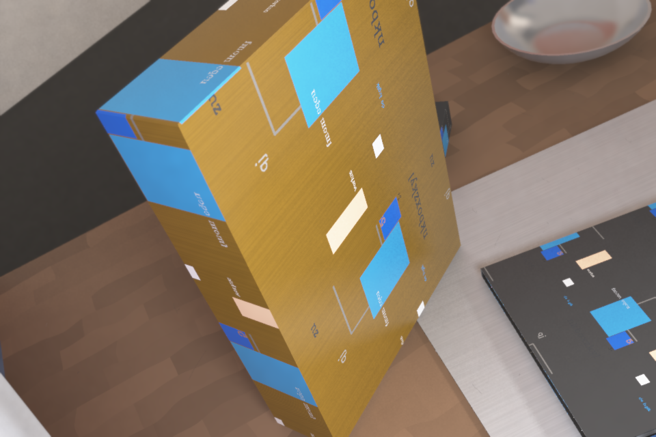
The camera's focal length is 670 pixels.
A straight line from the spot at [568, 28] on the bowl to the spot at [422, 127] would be 15 in long.
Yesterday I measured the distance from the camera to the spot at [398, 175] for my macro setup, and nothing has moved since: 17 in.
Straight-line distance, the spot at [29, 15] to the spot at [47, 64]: 8 in.
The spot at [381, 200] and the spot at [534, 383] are 6 in apart.
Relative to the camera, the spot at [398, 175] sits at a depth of 17 in.
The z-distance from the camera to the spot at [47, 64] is 103 in.
